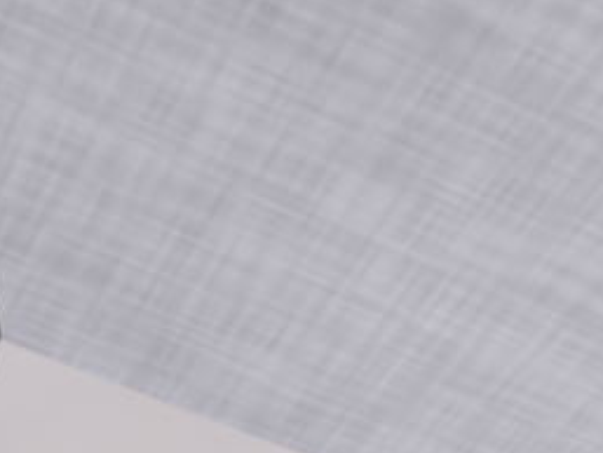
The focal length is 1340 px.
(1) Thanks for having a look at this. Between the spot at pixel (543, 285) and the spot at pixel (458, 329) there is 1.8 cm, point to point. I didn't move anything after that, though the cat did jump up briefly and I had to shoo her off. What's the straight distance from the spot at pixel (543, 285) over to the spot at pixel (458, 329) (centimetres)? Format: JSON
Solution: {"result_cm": 1.8}
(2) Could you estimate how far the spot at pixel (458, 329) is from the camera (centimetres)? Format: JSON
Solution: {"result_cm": 24}
